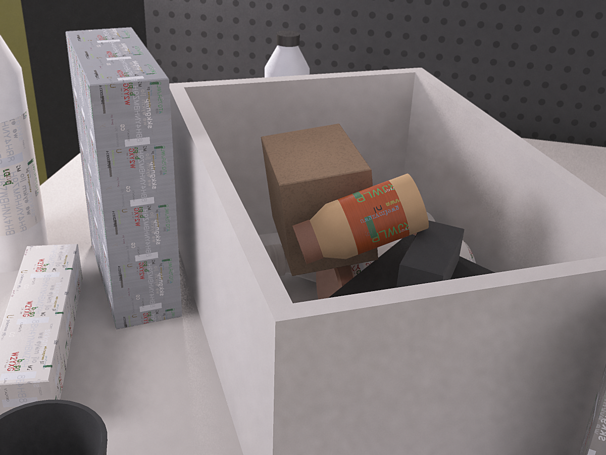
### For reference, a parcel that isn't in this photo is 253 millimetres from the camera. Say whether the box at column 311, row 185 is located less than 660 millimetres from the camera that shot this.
Yes.

